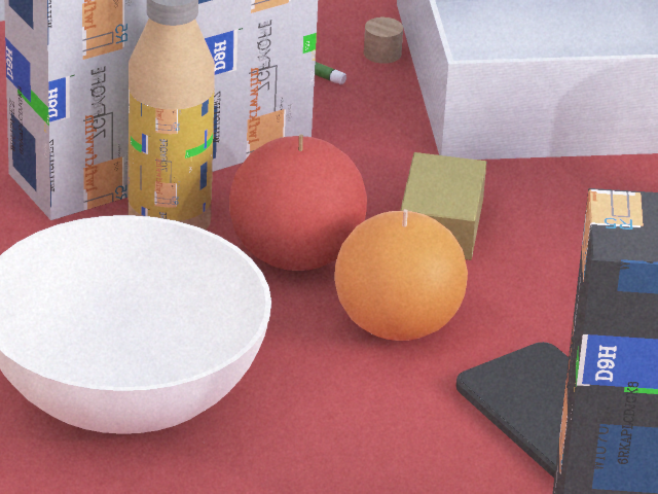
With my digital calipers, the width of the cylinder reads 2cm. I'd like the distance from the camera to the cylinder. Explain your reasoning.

Actual span ≈ 2.0 cm (as stated)
Edges: (364, 40), (401, 40)
Span in pixels = 401 − 364 = 37 px
Focal length ≈ 2820 px
Distance from the camera = focal length × actual span / span in pixels = 2820 × 2.0 / 37 = 152.4 cm
